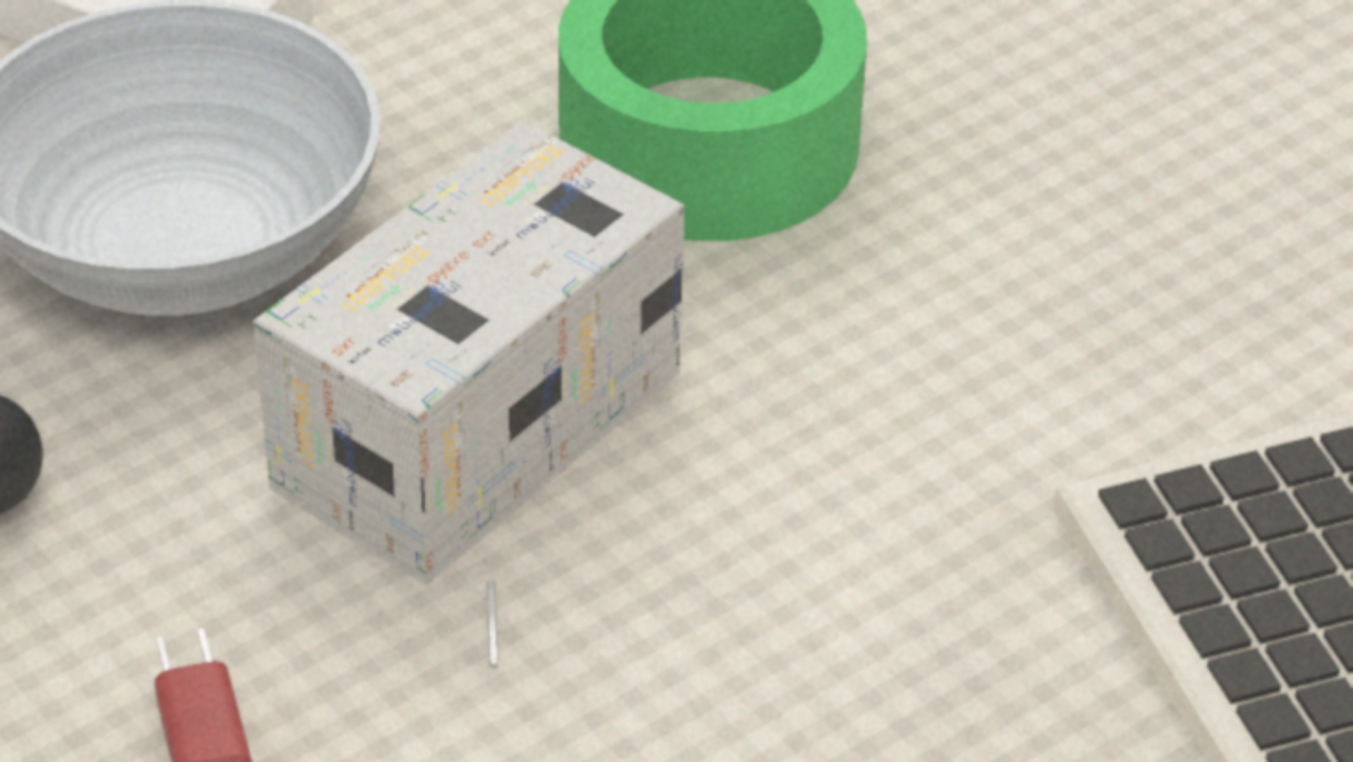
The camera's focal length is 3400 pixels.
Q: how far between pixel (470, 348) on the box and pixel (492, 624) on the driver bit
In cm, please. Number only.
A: 8.5
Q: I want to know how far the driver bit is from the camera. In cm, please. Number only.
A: 103.9
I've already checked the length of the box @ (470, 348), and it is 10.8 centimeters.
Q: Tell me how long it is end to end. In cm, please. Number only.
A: 10.8
